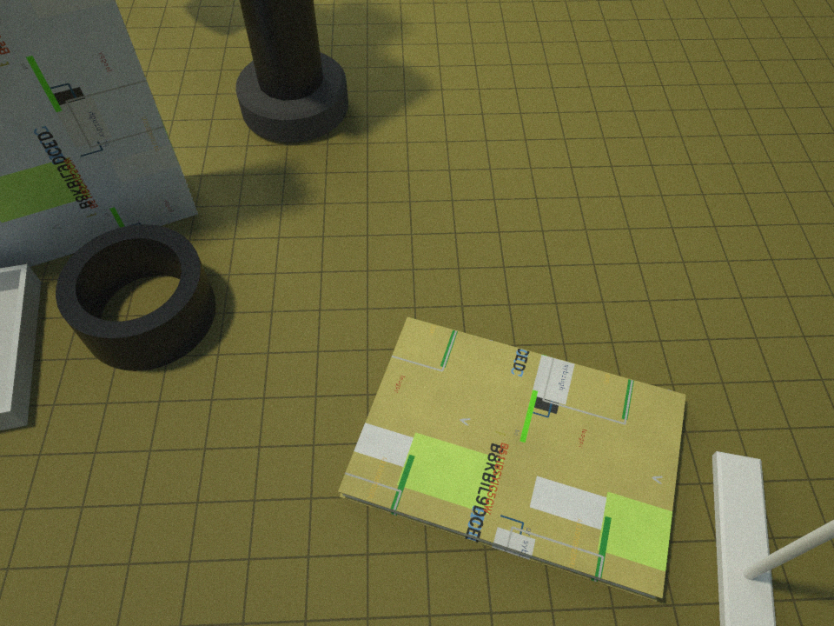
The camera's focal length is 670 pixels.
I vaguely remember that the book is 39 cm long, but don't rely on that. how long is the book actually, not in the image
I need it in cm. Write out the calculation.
Depth ≈ 46.2 cm
Edge pixels: (374, 400), (674, 499)
Apparent size = √((674 − 374)² + (499 − 400)²) = 316 px
Physical size = depth × apparent size ÷ focal length = 46.2 × 316 ÷ 670 = 21.8 cm
